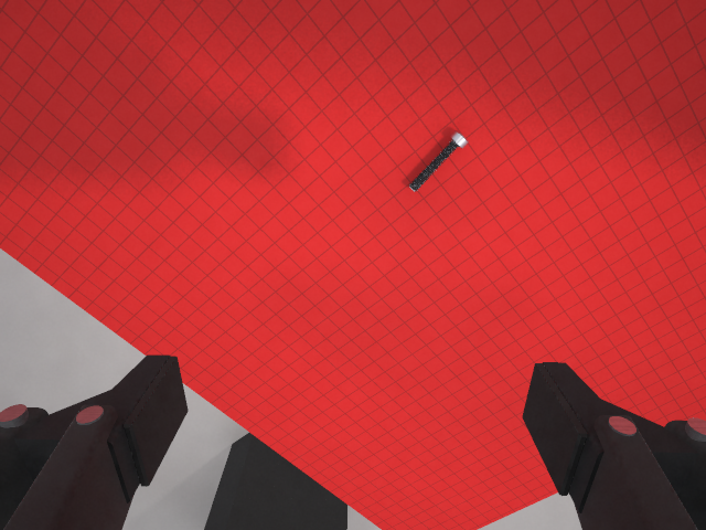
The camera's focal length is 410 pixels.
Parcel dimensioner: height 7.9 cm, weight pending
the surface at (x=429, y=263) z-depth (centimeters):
24.4
